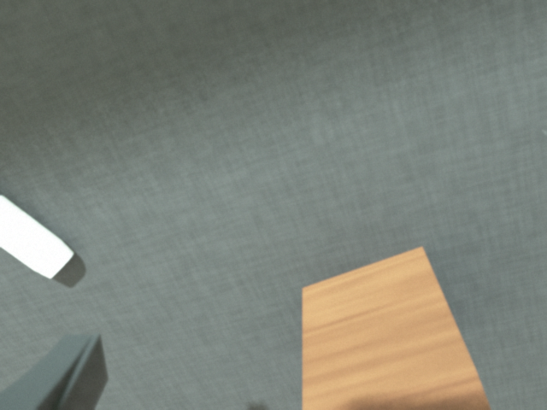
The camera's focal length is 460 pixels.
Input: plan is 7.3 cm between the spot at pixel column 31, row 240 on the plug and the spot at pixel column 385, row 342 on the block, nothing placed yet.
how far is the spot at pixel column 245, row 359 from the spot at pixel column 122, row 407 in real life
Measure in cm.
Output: 6.3 cm
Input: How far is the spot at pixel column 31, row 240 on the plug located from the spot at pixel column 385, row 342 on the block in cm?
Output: 11.7 cm
